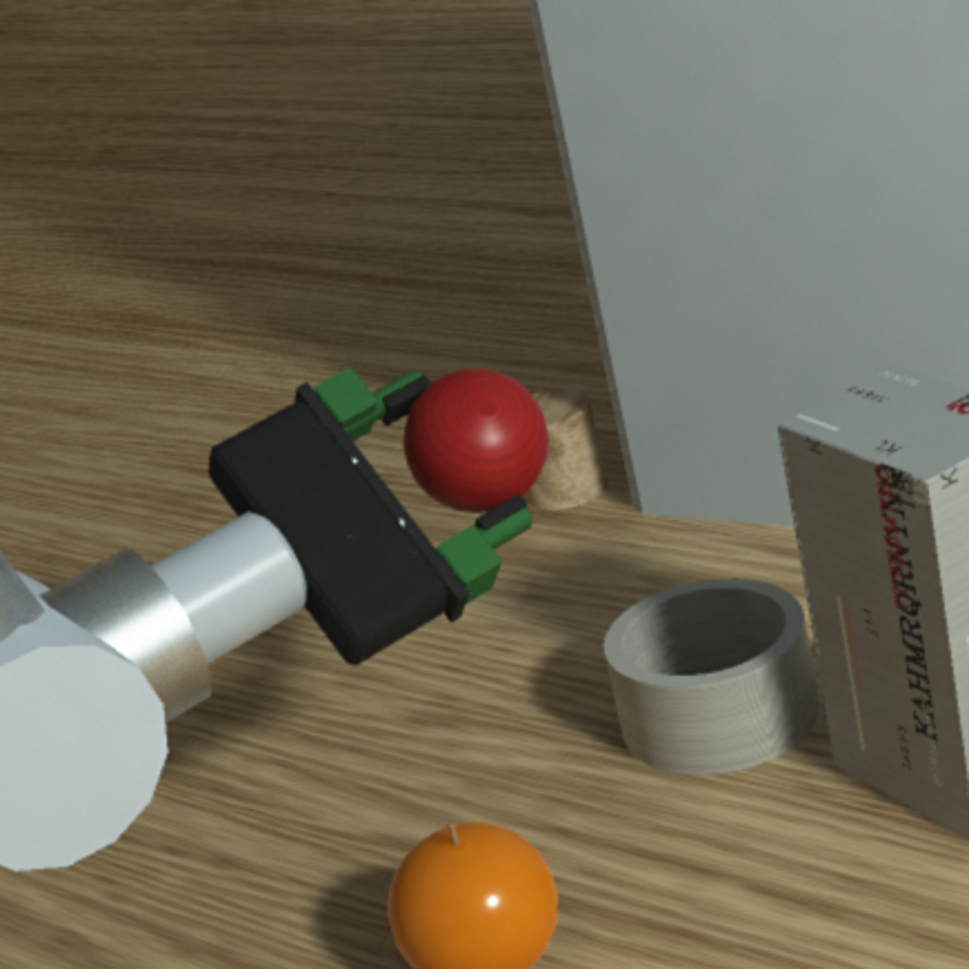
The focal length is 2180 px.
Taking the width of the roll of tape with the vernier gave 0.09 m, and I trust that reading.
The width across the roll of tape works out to 0.09 m.
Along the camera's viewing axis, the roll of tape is 0.96 m out.
